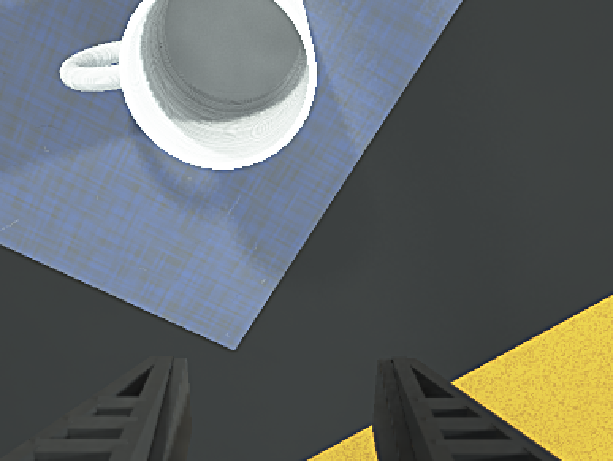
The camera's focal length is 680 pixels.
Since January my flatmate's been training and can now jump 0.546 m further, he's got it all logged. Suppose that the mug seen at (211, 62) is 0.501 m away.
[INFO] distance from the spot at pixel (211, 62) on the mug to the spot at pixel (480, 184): 0.234 m
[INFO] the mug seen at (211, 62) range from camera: 0.501 m
